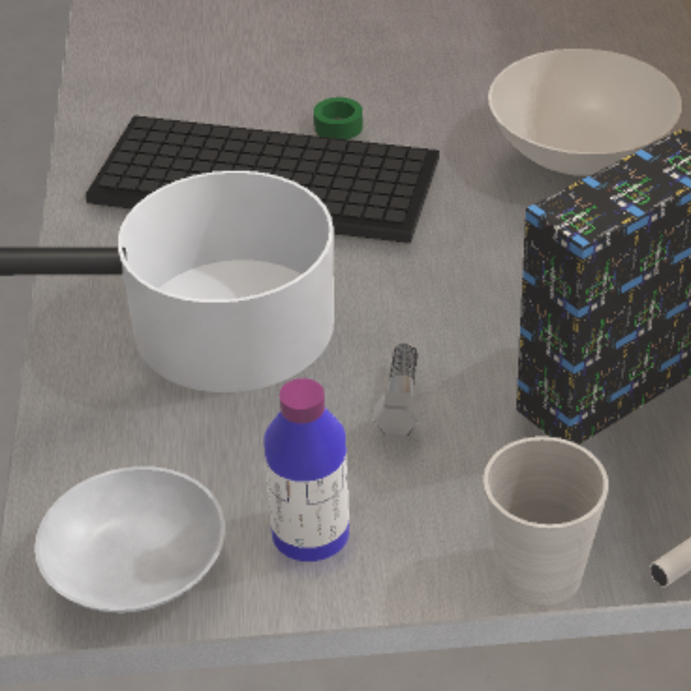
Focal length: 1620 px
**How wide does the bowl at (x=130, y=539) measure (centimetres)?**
12.9

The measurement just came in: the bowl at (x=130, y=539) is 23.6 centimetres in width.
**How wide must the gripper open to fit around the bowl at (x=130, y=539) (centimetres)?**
23.6

